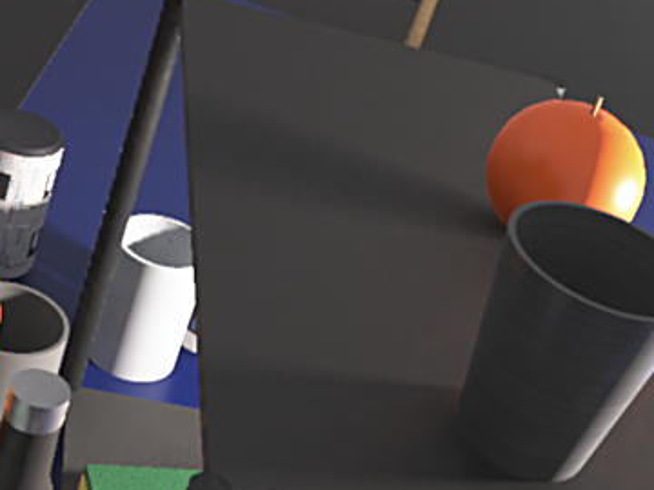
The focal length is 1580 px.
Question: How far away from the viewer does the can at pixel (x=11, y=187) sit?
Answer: 117.9 centimetres.

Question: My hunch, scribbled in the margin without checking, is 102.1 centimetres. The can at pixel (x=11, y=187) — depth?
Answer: Its depth is about 117.9 centimetres.

